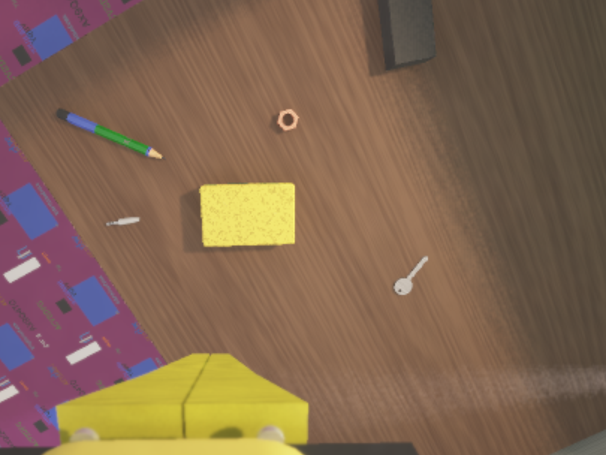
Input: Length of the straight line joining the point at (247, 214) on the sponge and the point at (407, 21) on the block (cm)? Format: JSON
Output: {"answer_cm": 23.9}
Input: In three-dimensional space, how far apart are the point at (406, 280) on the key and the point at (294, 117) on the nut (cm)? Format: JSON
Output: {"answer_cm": 22.8}
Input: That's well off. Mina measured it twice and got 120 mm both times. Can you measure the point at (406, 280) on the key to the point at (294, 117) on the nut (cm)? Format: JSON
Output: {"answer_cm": 12}
